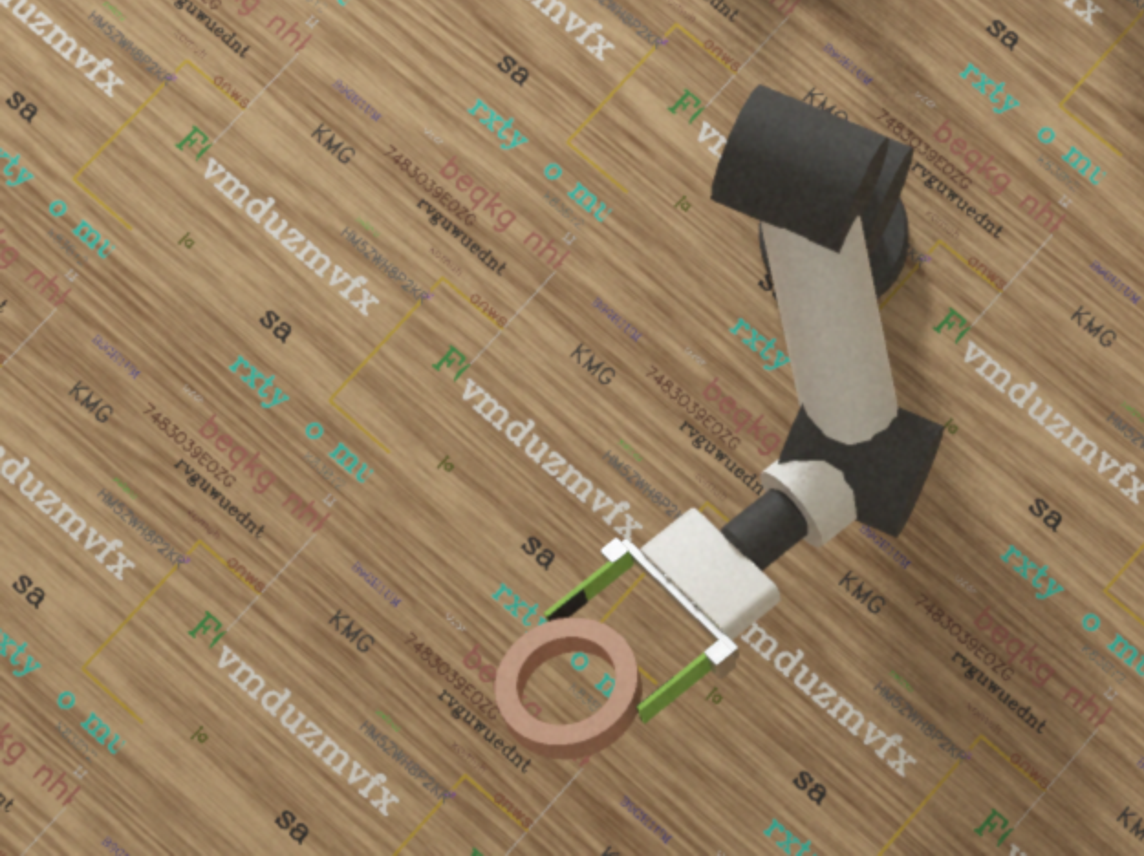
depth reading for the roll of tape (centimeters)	275
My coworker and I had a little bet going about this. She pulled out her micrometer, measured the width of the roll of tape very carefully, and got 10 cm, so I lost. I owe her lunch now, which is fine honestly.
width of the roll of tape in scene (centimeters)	10
